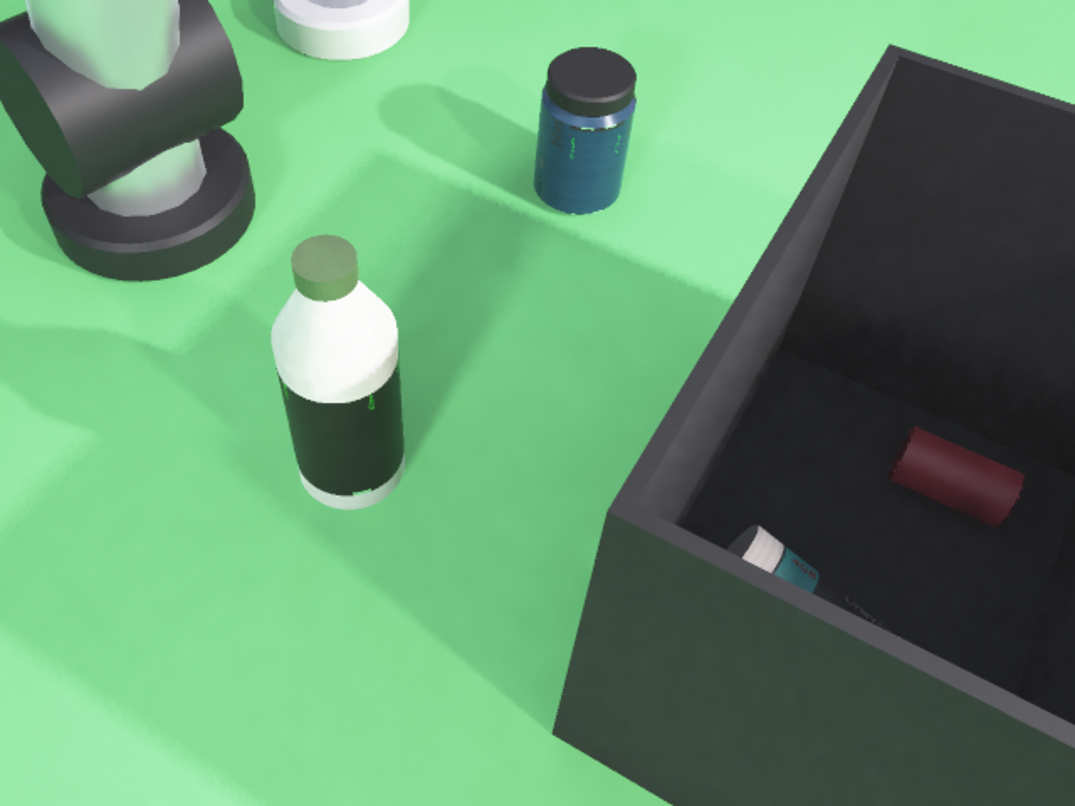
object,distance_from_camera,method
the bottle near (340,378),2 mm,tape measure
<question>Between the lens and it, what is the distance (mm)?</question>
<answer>2 mm can't be right. It looks like about 492 mm.</answer>
